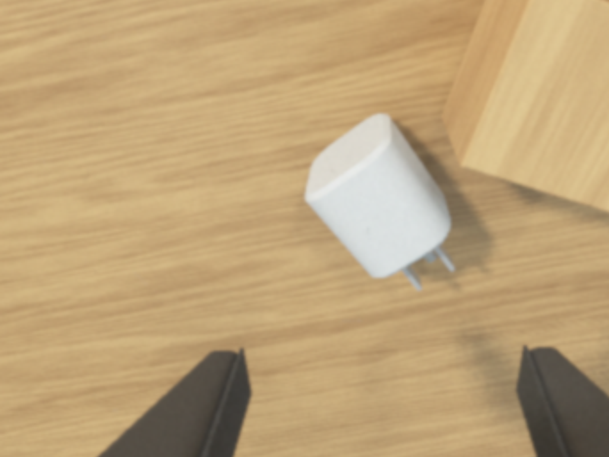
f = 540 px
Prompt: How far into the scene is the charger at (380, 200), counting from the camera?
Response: Seen from the camera, the charger at (380, 200) lies at a depth of 5.9 in.

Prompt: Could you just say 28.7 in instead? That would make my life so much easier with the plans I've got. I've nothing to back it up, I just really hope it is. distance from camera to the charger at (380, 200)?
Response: Relative to the camera, the charger at (380, 200) sits at a depth of 5.9 in.

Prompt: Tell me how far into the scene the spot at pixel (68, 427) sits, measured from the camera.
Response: The depth at the spot at pixel (68, 427) is 10.2 in.

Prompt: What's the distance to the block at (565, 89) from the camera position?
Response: Along the camera's viewing axis, the block at (565, 89) is 4.9 in out.

